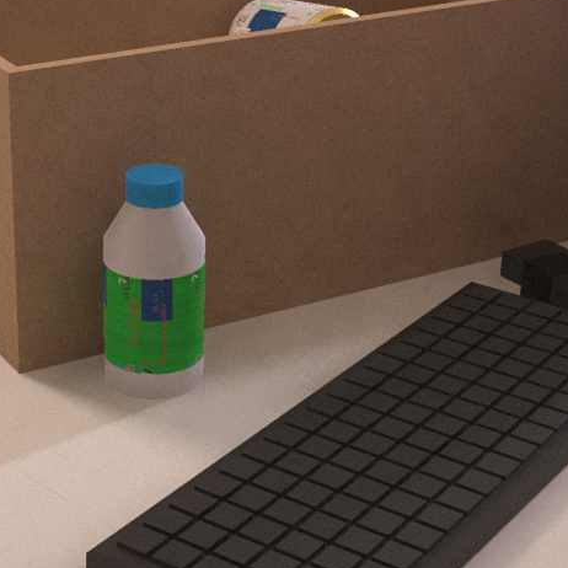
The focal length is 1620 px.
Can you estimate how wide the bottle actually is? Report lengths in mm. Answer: 53
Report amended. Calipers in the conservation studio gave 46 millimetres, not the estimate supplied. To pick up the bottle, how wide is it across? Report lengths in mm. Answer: 46
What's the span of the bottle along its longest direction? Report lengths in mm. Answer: 108
